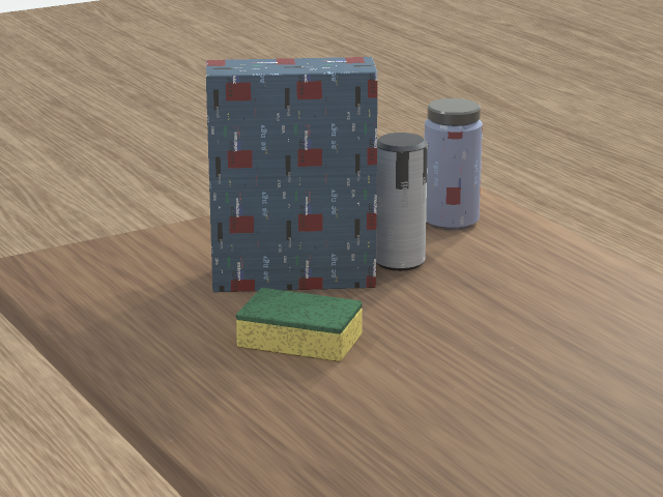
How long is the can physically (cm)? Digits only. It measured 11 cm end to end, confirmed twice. 11
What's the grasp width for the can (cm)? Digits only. 4
